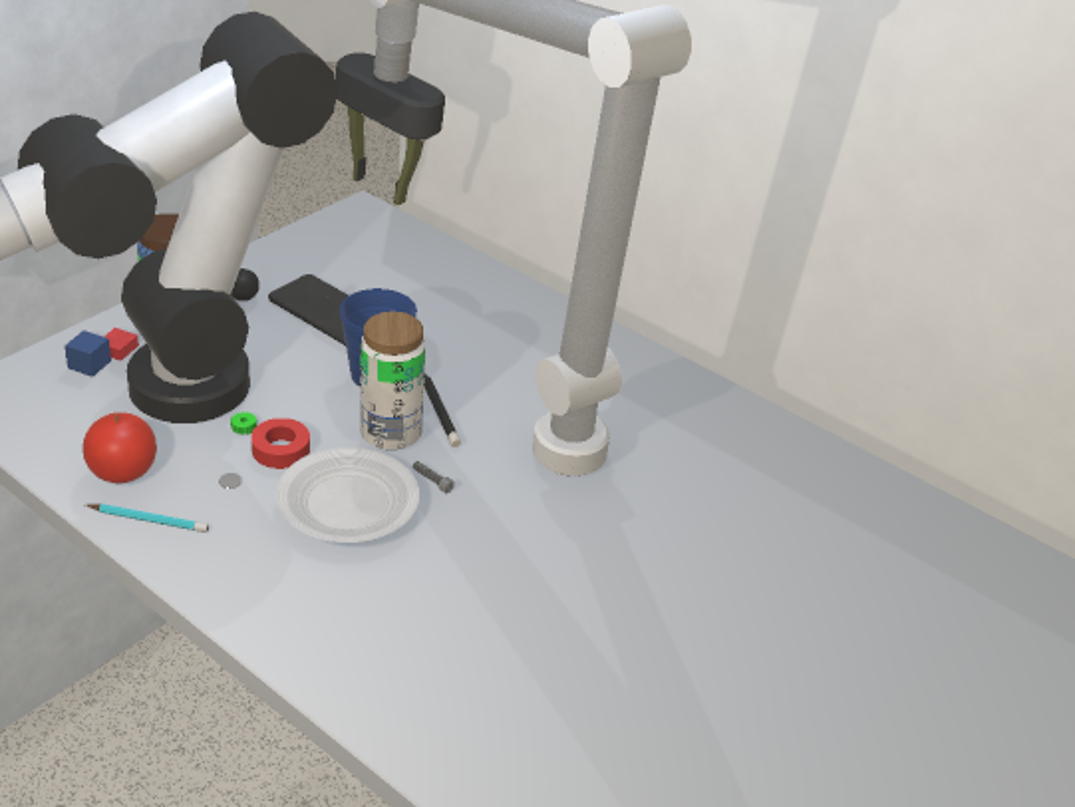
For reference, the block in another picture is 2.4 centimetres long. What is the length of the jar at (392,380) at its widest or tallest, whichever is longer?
15 centimetres

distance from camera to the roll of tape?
156 centimetres

